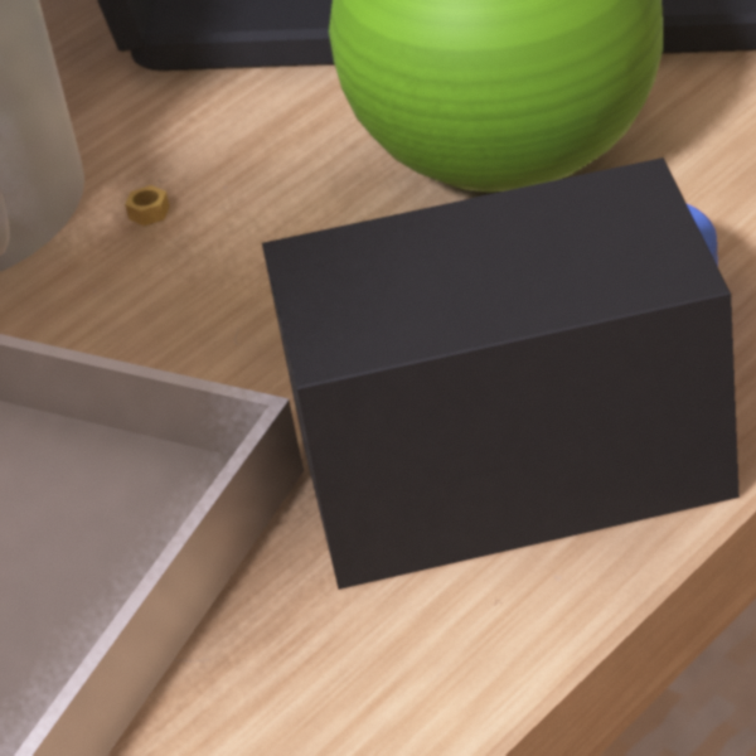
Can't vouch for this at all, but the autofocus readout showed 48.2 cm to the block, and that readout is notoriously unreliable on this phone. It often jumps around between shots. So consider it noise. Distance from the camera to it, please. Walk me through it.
Actual size ~ 8.8 cm
Edge pixels: (298, 416), (731, 324)
Size in pixels = sqrt((731 - 298)**2 + (416 - 324)**2) = 443 px
Focal length ~ 2310 px
Distance = focal length * actual size / size in pixels = 2310 * 8.8 / 443 = 45.9 cm
